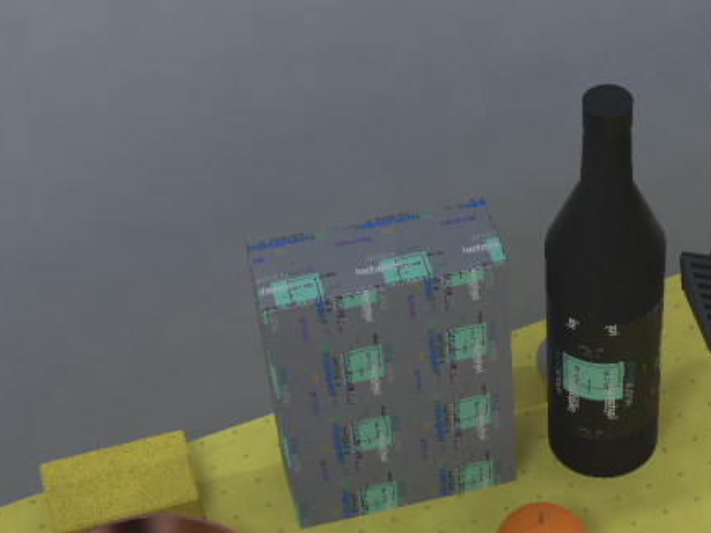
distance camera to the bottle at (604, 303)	47.8 inches
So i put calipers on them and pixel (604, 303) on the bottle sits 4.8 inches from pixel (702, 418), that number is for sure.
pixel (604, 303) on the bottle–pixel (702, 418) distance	4.8 inches
